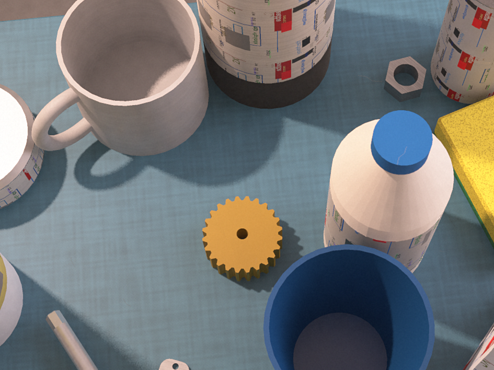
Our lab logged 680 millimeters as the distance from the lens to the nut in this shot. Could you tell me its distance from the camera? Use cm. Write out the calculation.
Depth ≈ 68.0 cm (as stated)
No estimate is needed, so the answer is 68.0 cm.
